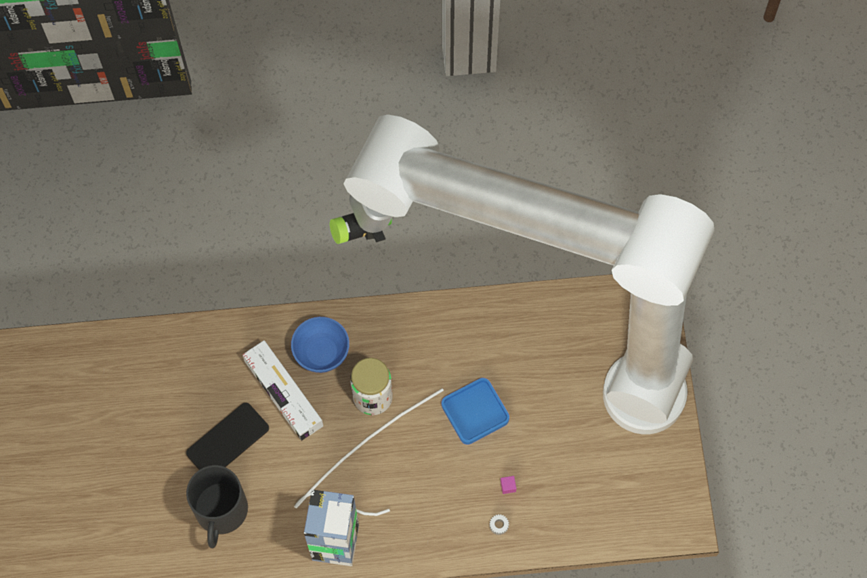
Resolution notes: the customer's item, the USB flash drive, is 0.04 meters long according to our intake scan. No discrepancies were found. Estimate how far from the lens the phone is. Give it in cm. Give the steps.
True size ≈ 14.1 cm
Edge pixels: (196, 466), (258, 414)
Size in pixels = √((258 - 196)² + (466 - 414)²) = 81 px
Focal length ≈ 1770 px
Distance from the camera = focal length × true size / size in pixels = 1770 × 14.1 / 81 = 308.1 cm
